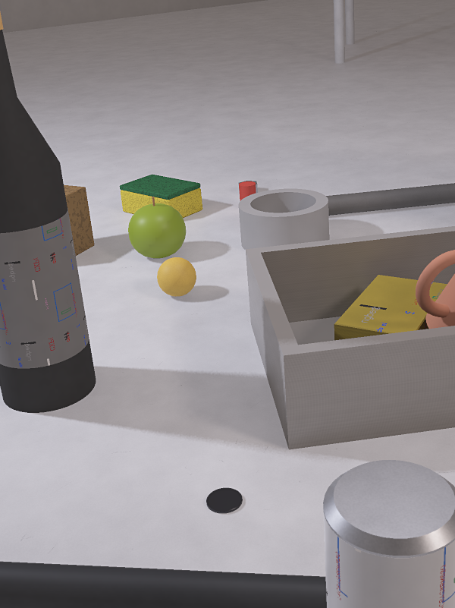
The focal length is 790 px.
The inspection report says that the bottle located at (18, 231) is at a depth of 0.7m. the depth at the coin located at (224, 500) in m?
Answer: ~0.632m
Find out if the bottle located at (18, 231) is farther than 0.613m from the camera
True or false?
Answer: true
